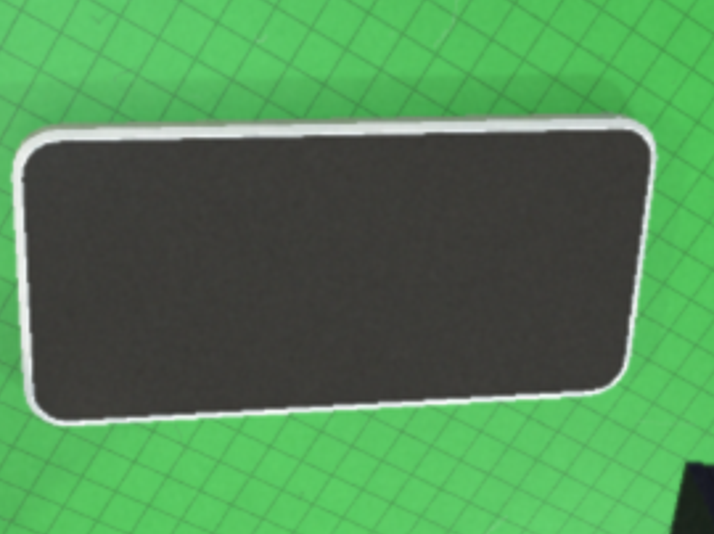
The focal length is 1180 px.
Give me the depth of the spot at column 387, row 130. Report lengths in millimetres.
~258 millimeters.
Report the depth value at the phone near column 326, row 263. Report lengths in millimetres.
~266 millimeters.
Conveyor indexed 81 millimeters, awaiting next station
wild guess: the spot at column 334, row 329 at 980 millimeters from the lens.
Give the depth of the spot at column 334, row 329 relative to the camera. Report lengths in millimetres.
~272 millimeters.
